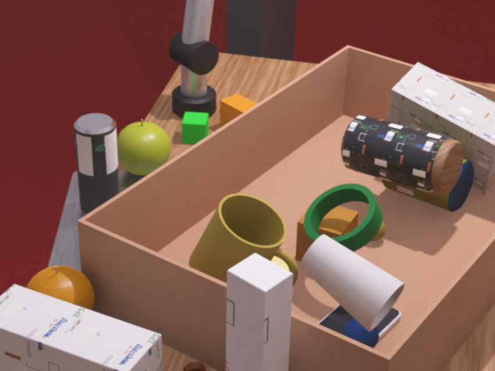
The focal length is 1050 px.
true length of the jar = 0.161 m.
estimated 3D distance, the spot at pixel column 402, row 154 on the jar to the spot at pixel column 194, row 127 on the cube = 0.359 m.
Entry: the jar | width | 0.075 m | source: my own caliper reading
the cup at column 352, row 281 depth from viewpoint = 1.129 m.
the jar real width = 0.075 m.
